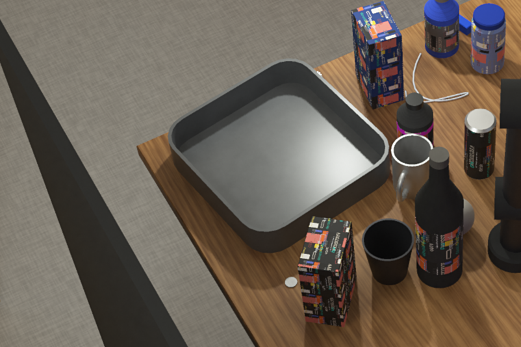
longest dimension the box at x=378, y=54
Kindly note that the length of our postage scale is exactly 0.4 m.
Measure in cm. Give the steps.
Distance from the camera ≈ 252.2 cm
Edge pixels: (374, 3), (382, 105)
Size in the image = √((382 - 374)² + (105 - 3)²) = 102 px
Focal length ≈ 1430 px
Actual size = distance from the camera · size in the image / focal length = 252.2 · 102 / 1430 = 18.0 cm
